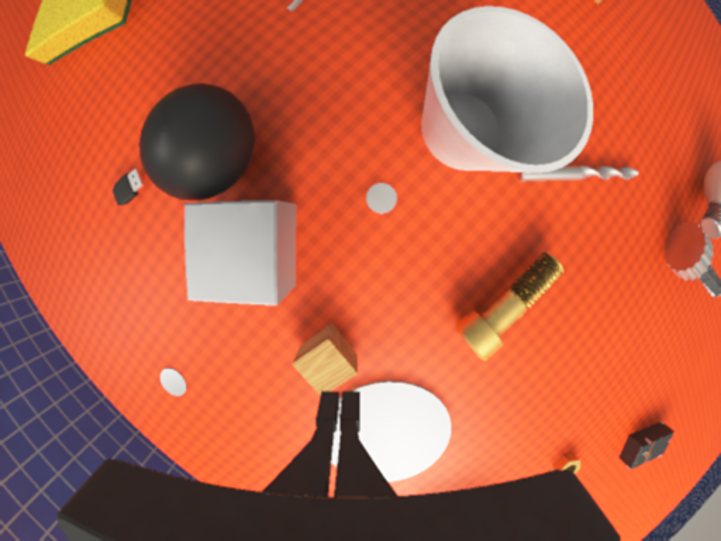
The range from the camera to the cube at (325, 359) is 0.18 meters.
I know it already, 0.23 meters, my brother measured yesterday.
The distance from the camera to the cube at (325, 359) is 0.23 meters.
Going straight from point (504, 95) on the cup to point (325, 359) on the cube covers 0.24 meters.
